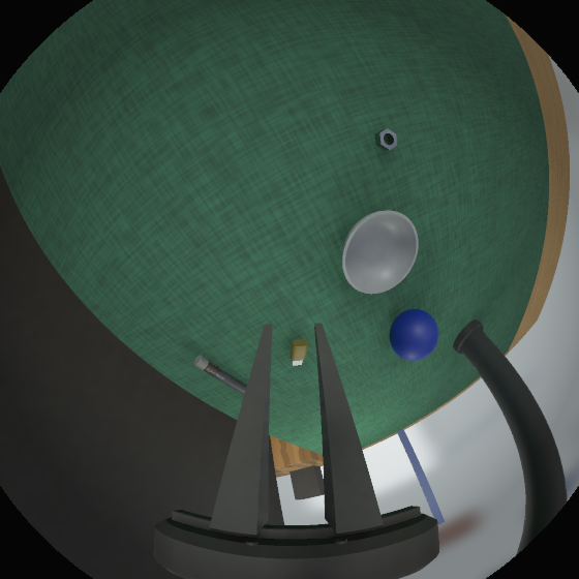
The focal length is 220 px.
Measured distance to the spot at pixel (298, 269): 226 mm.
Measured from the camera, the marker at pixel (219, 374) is 274 mm away.
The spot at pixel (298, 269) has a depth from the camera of 226 mm.
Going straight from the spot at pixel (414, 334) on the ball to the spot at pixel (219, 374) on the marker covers 262 mm.
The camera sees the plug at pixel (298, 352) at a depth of 272 mm.
